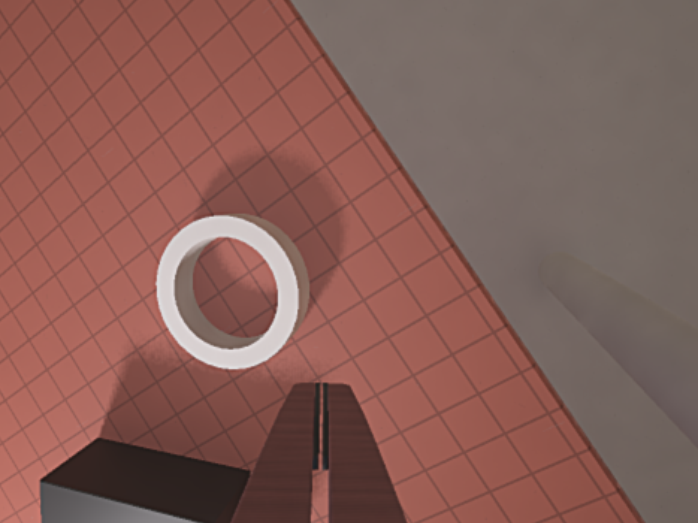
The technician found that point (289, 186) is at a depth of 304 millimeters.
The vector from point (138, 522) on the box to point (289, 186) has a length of 242 millimeters.
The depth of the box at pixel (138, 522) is 303 millimeters.
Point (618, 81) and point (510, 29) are 247 millimeters apart.
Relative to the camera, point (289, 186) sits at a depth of 304 millimeters.
